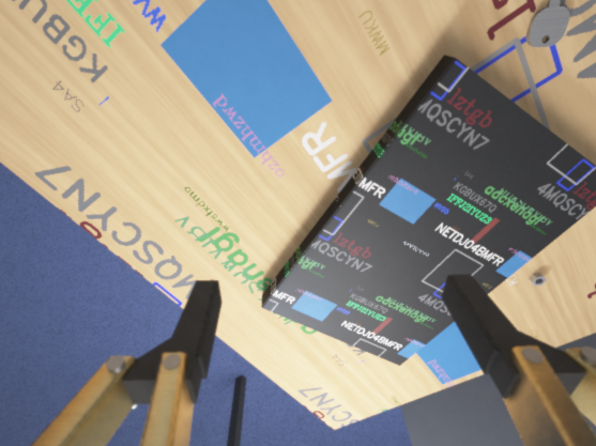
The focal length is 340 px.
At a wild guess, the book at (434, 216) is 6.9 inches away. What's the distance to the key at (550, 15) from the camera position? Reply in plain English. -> The key at (550, 15) sits about 7.4 inches away.
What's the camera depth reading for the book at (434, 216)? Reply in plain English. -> Around 9.4 inches.
